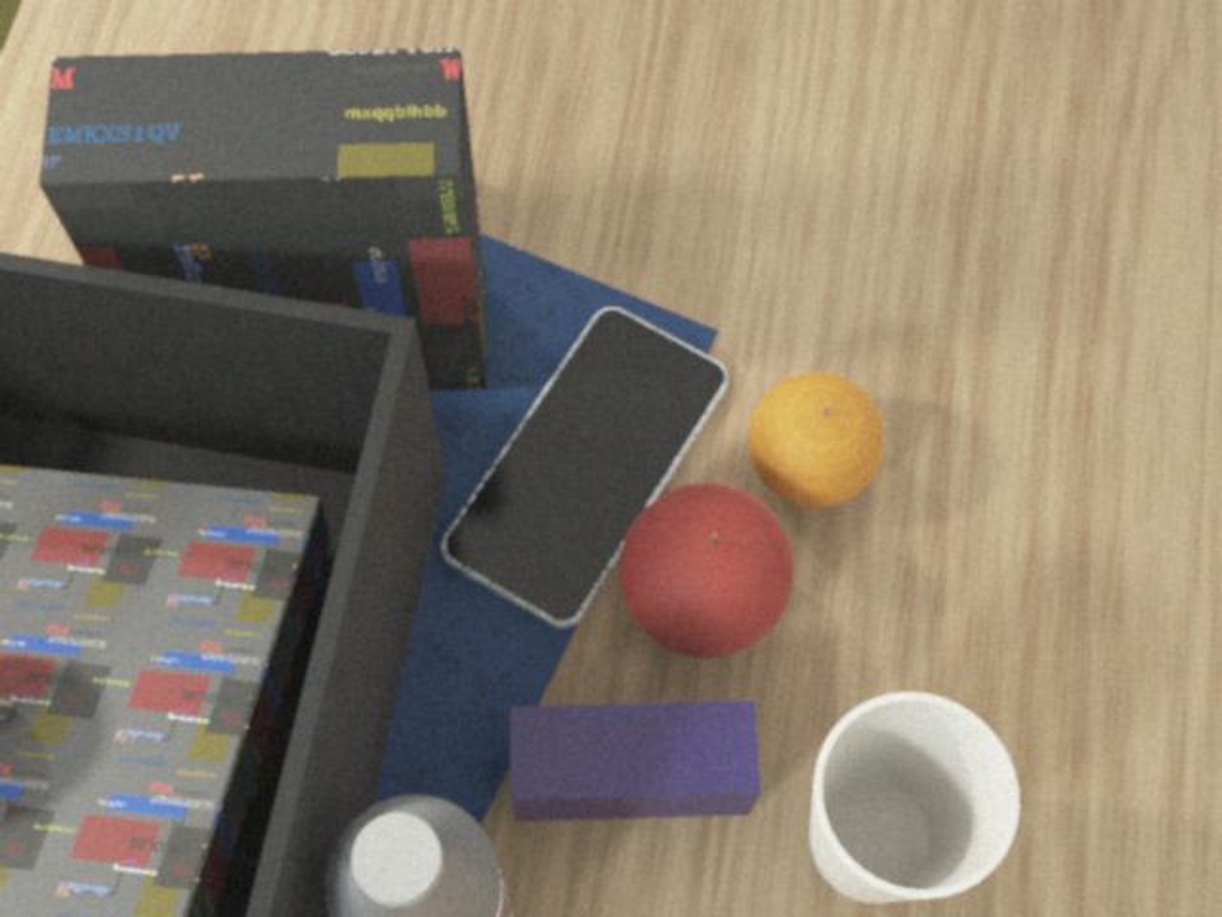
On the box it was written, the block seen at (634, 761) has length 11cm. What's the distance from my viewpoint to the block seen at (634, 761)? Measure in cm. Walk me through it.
True size = 11.0 cm (your figure)
Opposite edges: (513, 764), (757, 757)
Size in pixels = sqrt((757 - 513)^2 + (764 - 757)^2) = 244 px
Focal length ≈ 1650 px
Distance from the camera = focal length * true size / size in pixels = 1650 * 11.0 / 244 = 74.4 cm
